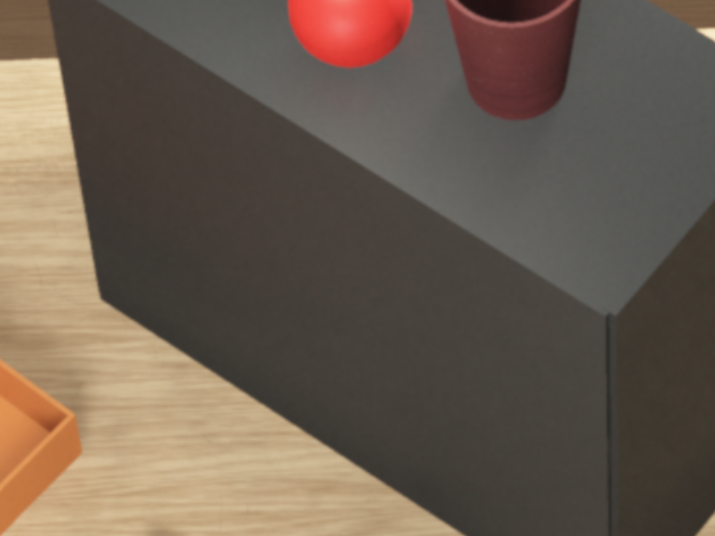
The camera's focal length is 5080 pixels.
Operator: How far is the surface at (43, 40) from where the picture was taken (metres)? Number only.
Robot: 4.51
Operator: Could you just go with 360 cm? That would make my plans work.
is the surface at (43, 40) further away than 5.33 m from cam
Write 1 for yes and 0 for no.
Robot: 0
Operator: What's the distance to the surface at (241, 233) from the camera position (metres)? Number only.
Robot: 3.04
